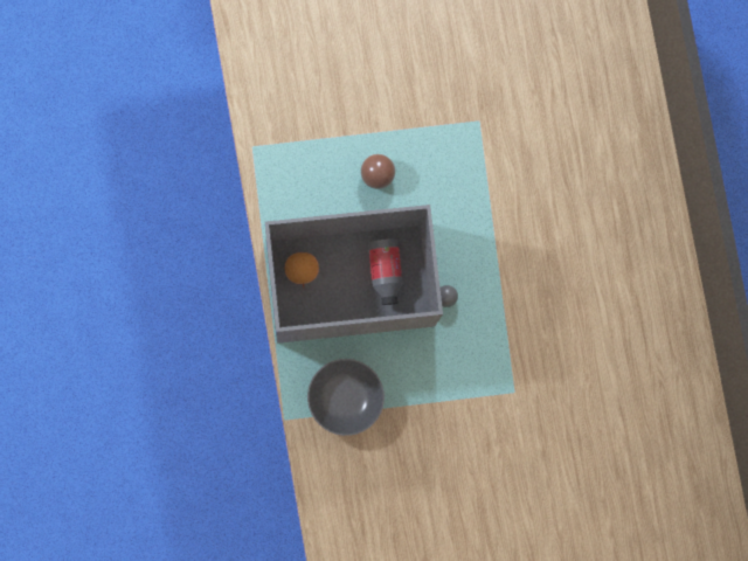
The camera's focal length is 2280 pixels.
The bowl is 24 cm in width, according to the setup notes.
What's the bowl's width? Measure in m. 0.24 m
